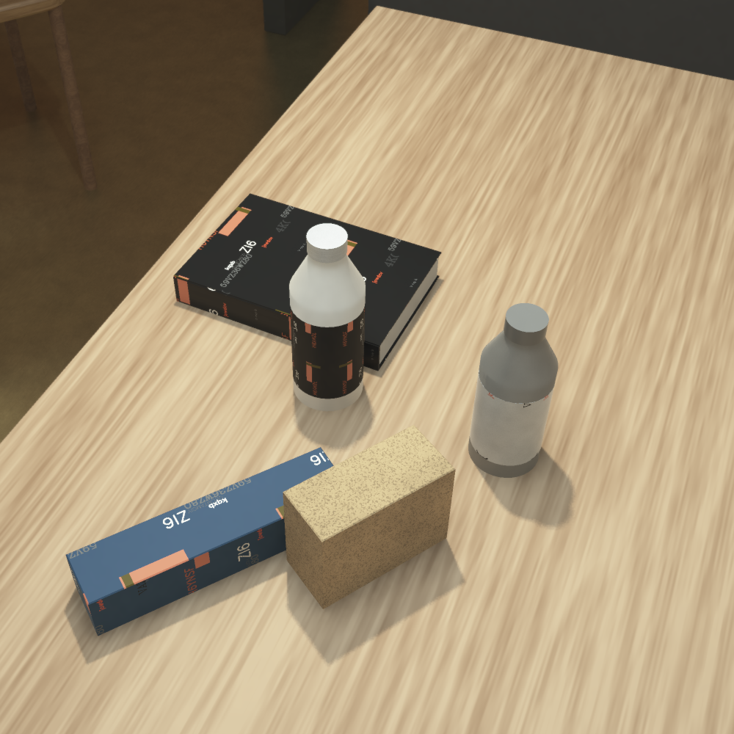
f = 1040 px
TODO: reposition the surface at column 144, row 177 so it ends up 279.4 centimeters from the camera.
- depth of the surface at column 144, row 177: 237 centimeters
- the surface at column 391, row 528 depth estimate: 70.5 centimeters
